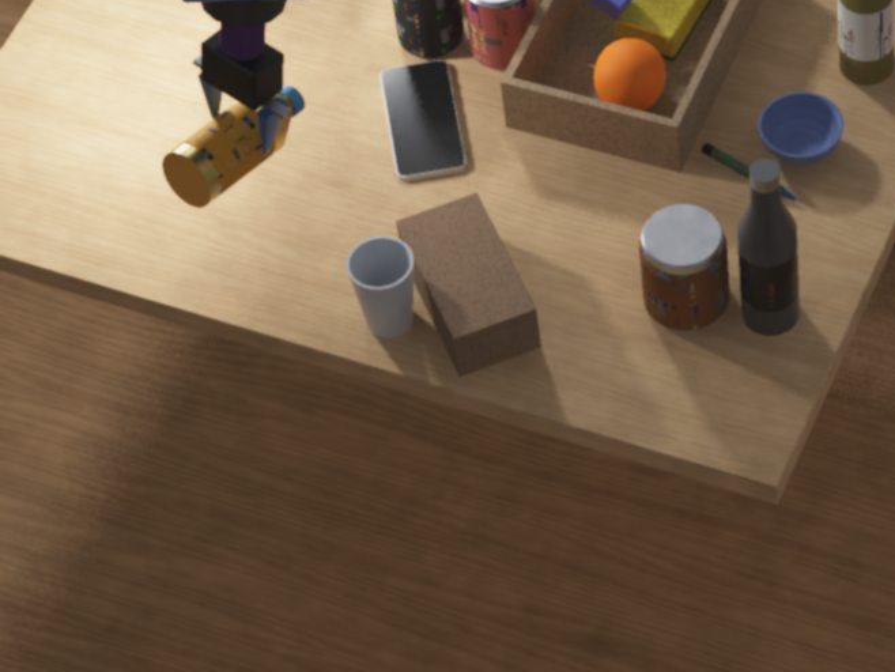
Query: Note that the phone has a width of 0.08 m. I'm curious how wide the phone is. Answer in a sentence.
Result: For the phone, the width is 0.08 m.
